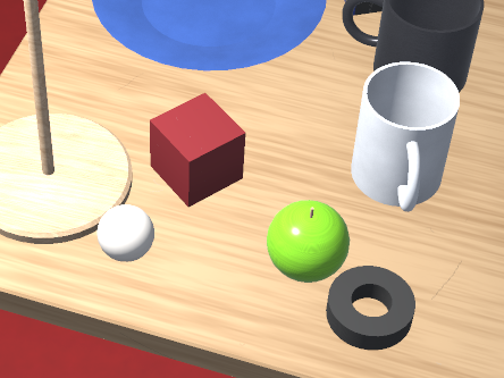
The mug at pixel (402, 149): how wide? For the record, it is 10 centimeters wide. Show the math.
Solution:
Real size = 10.0 cm (from the question)
So the width is 10.0 cm.
